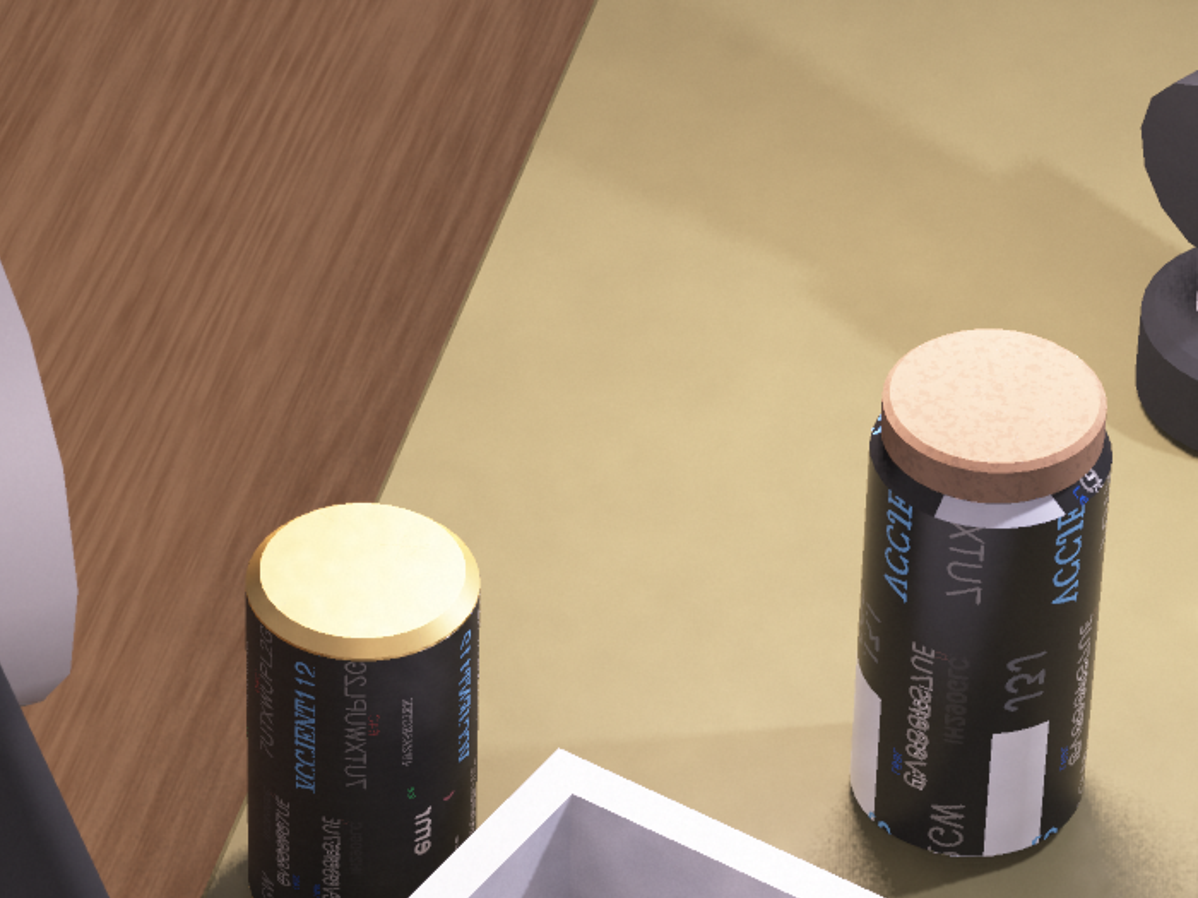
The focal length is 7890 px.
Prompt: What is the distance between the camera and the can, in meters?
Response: 2.21

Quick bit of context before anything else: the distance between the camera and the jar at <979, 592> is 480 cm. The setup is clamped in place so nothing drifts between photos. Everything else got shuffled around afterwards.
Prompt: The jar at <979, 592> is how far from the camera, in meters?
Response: 4.8

